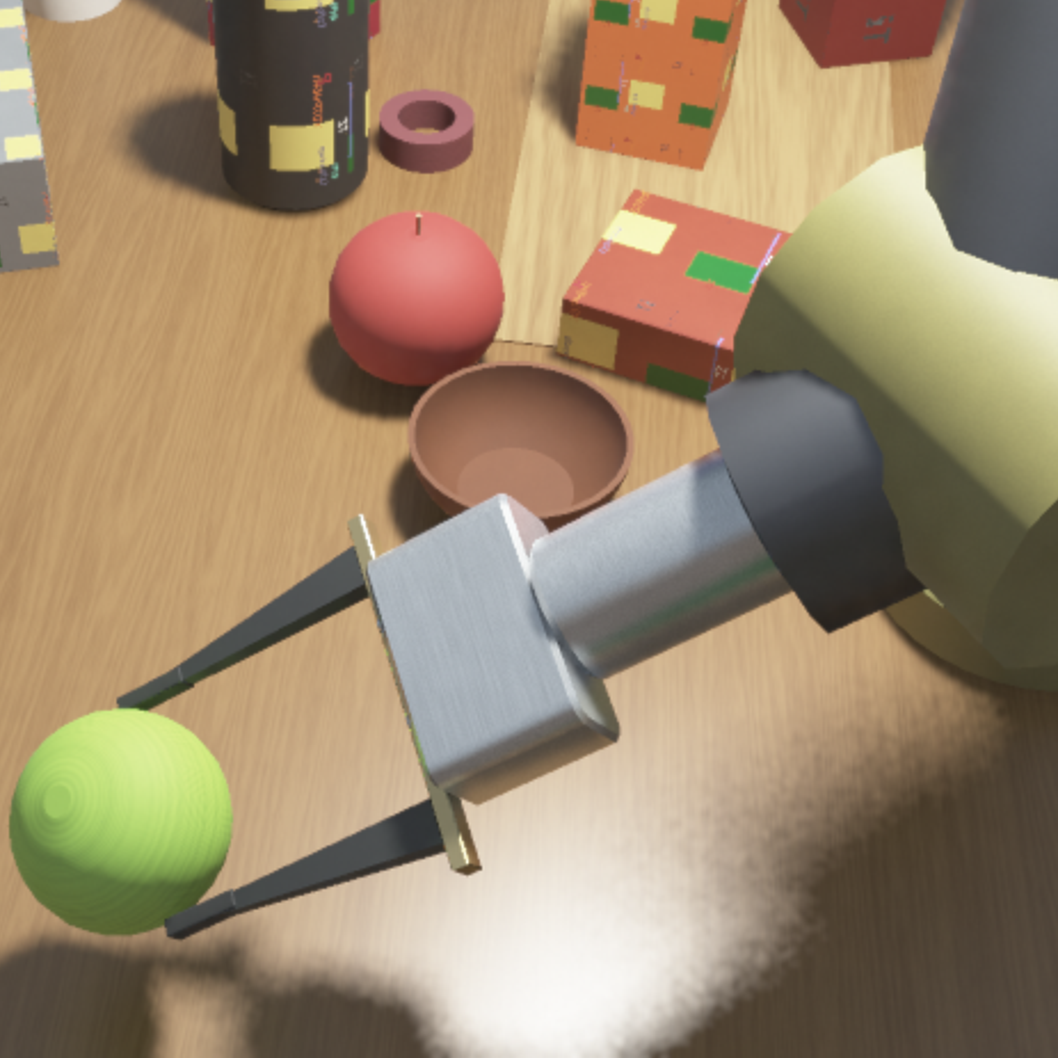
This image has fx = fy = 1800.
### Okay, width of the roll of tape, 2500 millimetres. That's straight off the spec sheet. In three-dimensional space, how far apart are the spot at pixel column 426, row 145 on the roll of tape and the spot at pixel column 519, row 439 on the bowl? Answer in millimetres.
Somewhere around 219 millimetres.

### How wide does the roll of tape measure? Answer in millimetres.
About 50 millimetres, going by the photo. Is 2500 millimetres a typo?

